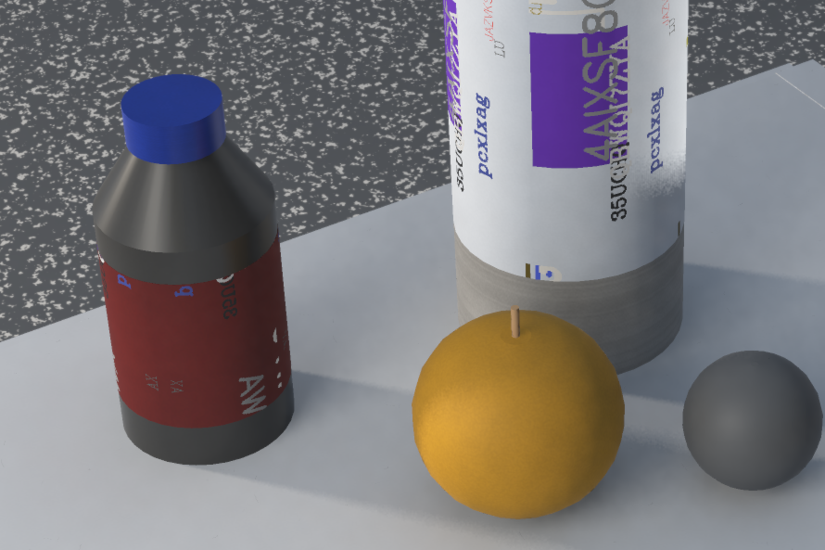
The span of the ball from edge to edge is 42 mm.
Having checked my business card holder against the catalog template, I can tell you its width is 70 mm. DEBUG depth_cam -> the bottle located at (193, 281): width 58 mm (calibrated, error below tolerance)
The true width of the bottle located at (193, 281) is 58 mm.
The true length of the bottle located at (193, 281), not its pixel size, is 133 mm.
